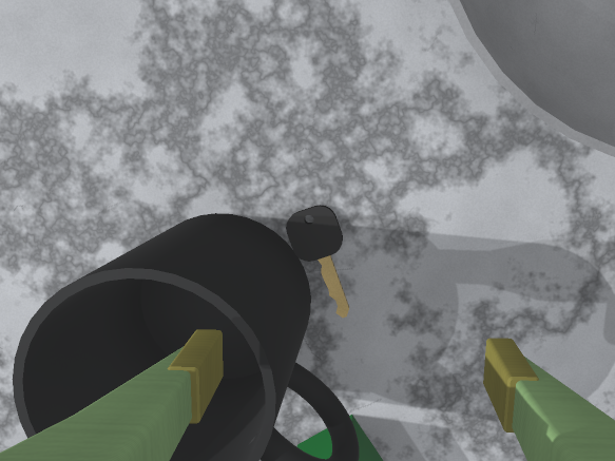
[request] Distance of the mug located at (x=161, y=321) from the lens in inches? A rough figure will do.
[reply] Close to 10 in.
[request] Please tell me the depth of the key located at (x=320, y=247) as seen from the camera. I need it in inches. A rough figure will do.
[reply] Around 10 in.
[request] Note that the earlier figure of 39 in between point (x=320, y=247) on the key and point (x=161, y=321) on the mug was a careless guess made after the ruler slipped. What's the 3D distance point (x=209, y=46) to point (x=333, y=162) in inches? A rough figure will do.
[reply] approx 3 in
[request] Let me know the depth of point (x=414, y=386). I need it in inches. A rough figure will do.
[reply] Approximately 10 in.
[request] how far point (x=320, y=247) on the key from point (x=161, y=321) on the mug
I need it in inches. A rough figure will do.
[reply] 3 in or so.
